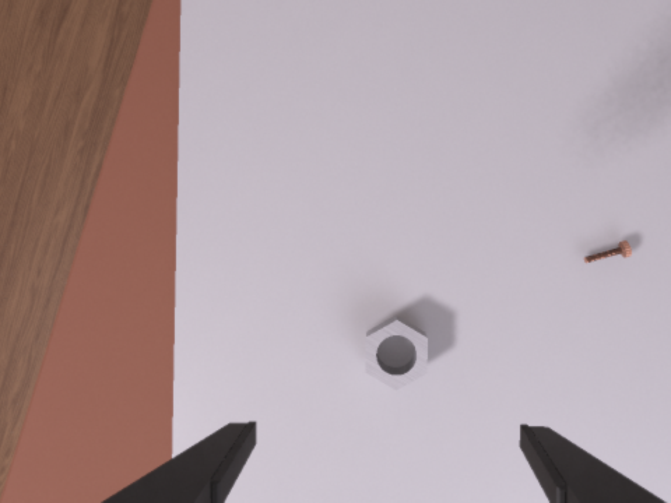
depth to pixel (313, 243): 256 mm.
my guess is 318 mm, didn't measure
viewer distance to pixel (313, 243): 256 mm.
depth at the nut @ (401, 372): 246 mm.
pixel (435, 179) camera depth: 251 mm.
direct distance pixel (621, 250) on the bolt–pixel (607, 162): 38 mm.
